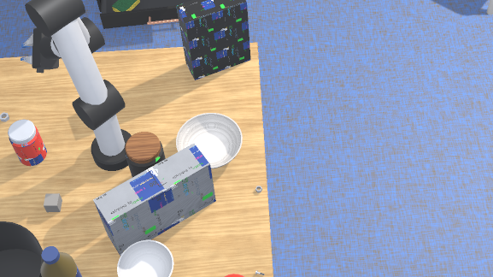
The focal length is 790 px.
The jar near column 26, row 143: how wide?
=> 0.06 meters
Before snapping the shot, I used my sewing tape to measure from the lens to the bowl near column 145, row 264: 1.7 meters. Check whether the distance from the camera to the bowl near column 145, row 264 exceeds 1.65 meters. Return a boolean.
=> true
